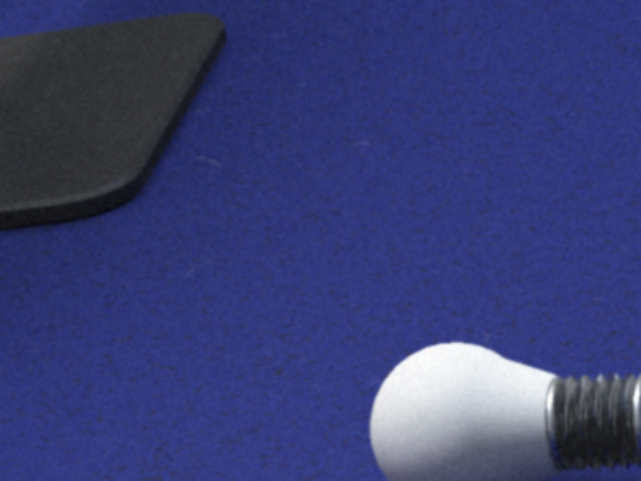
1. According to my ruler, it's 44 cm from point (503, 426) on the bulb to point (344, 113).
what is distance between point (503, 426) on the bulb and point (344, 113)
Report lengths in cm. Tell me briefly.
It comes to 44 centimeters.
